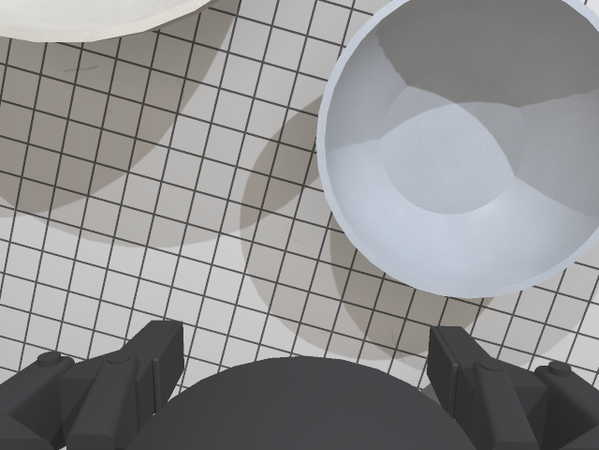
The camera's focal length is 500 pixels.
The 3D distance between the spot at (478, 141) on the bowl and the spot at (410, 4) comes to 0.066 m.
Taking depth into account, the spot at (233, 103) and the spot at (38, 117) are 0.085 m apart.
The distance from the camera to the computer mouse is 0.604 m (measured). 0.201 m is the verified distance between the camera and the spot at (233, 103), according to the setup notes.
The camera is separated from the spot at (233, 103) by 0.201 m.
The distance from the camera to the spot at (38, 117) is 0.207 m.
